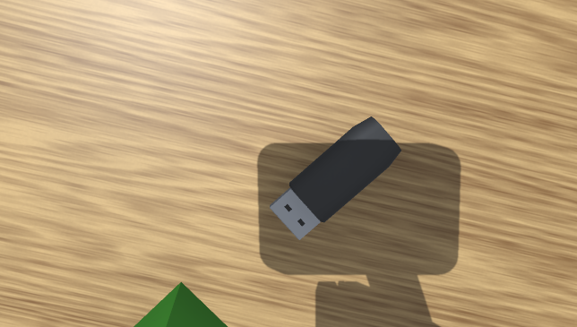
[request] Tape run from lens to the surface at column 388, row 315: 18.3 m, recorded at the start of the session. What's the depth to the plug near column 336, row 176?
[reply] 16.5 cm.
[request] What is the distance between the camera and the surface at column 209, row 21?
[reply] 16.5 cm.
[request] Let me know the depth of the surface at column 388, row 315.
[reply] About 18.3 cm, going by the photo. Is 18.3 m a typo?
